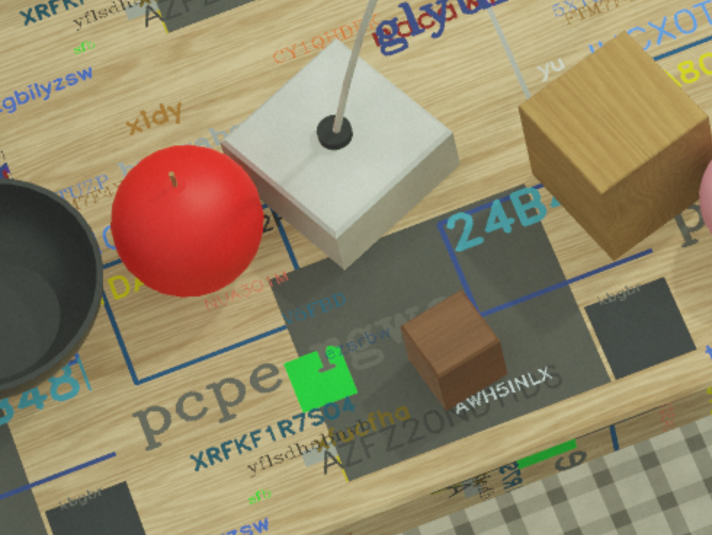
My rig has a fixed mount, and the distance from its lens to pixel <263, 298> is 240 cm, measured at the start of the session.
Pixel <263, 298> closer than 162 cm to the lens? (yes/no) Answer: No
